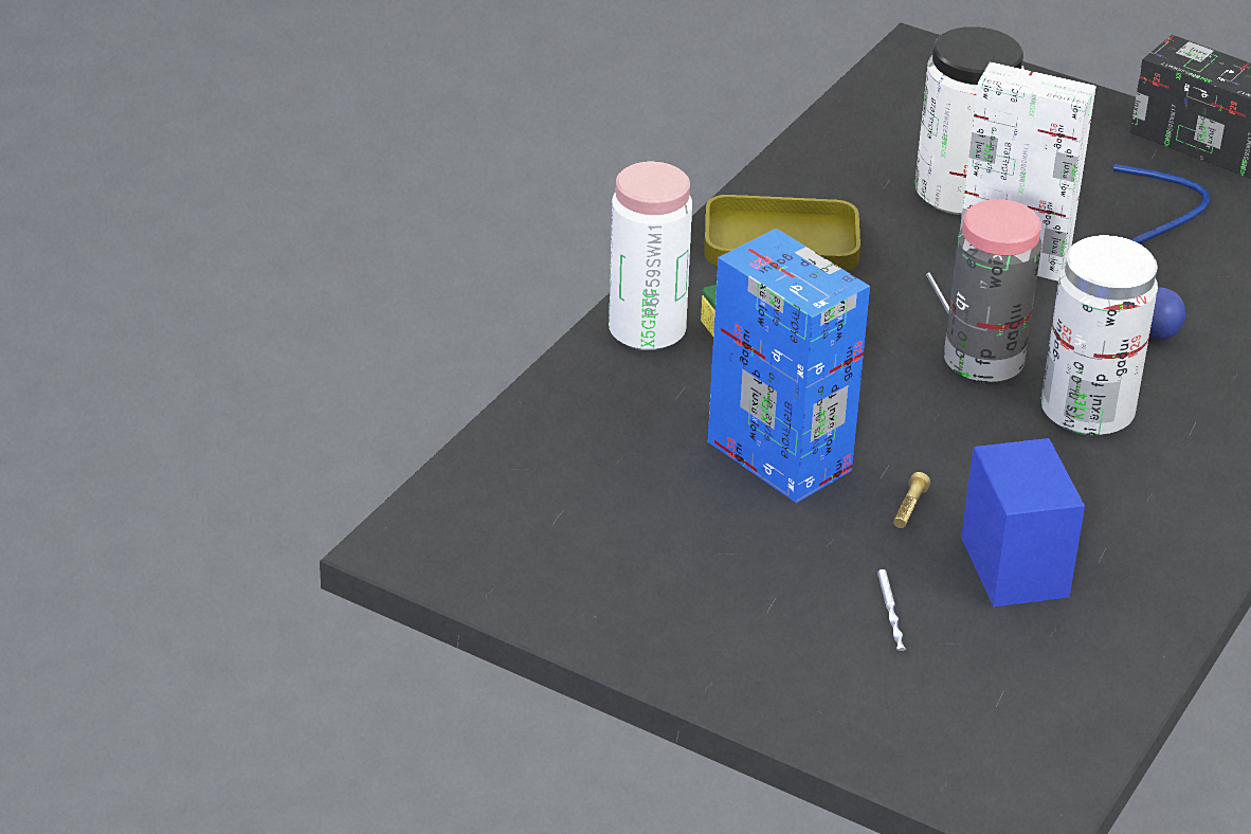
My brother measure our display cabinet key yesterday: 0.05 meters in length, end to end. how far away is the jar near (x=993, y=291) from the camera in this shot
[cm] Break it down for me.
Actual span ≈ 14.6 cm
Edge pixels: (979, 381), (1005, 200)
Apparent span = sqrt((1005 - 979)^2 + (381 - 200)^2) = 183 px
Focal length ≈ 2710 px
Depth = focal length * actual span / apparent span = 2710 * 14.6 / 183 = 216.2 cm
